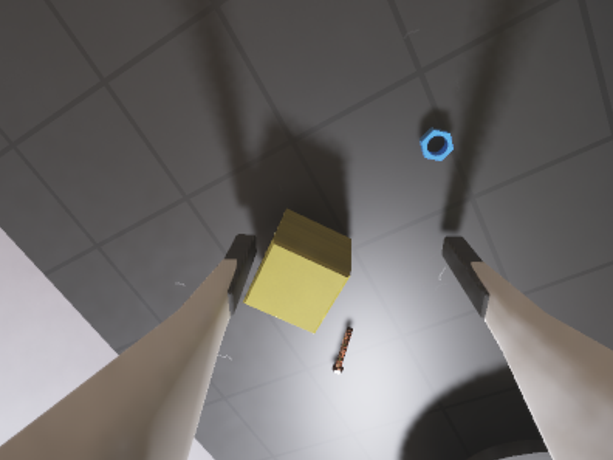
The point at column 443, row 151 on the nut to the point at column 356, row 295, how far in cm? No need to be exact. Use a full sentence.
The point at column 443, row 151 on the nut and the point at column 356, row 295 are 7 cm apart.
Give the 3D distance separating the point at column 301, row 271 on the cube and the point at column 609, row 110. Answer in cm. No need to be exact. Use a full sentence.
The Euclidean distance from the point at column 301, row 271 on the cube to the point at column 609, row 110 measures 11 cm.
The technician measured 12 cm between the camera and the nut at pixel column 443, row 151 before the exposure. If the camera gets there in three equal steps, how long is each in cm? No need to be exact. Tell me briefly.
It works out to 4 cm.
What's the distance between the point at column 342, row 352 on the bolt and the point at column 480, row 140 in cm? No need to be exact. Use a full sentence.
From the point at column 342, row 352 on the bolt to the point at column 480, row 140 it is 10 cm.
